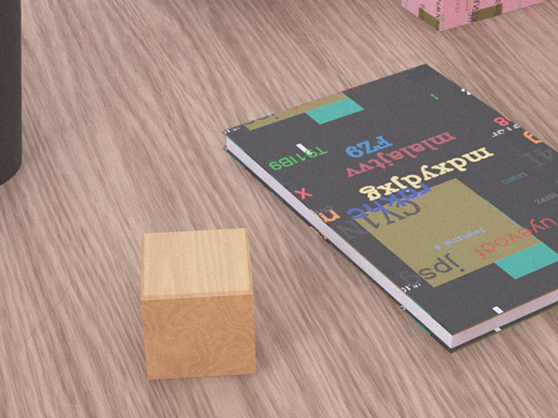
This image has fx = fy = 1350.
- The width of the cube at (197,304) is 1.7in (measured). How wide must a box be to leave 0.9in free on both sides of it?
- It works out to 3.5in.
